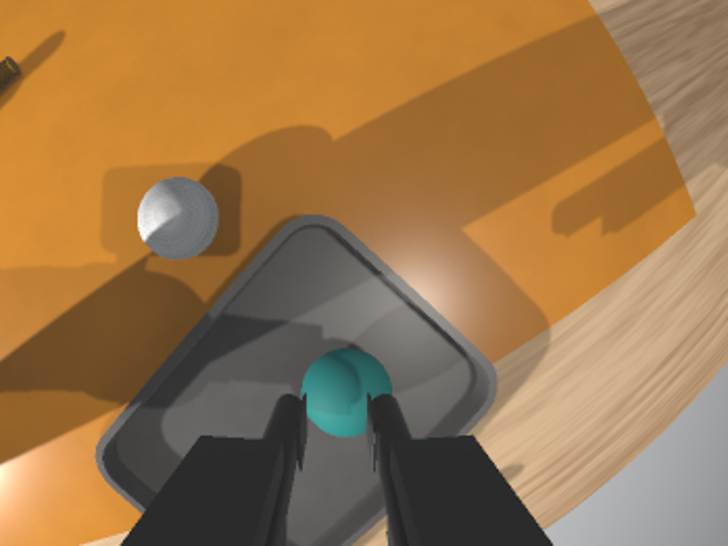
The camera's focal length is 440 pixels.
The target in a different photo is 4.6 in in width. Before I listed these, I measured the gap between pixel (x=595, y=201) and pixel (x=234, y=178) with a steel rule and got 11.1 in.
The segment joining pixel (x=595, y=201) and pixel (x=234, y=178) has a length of 11.1 in.
